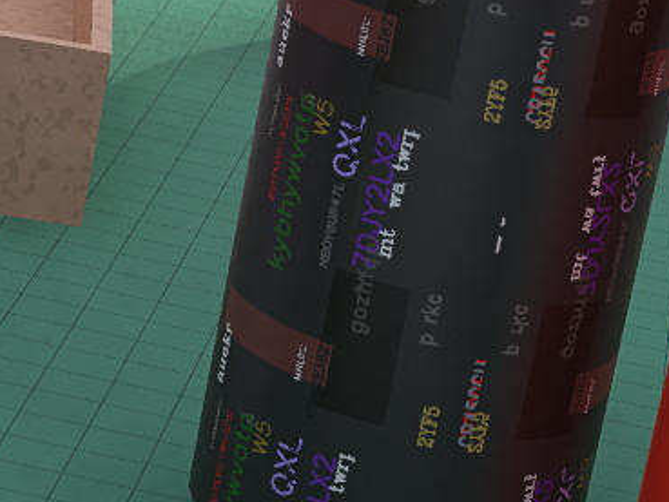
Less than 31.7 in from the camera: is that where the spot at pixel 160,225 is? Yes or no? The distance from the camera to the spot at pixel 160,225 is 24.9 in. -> Yes
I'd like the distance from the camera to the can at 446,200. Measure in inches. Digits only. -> 18.5
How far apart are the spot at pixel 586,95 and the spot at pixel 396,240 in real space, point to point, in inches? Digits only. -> 1.2
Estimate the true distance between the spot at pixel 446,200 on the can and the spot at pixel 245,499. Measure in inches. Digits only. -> 2
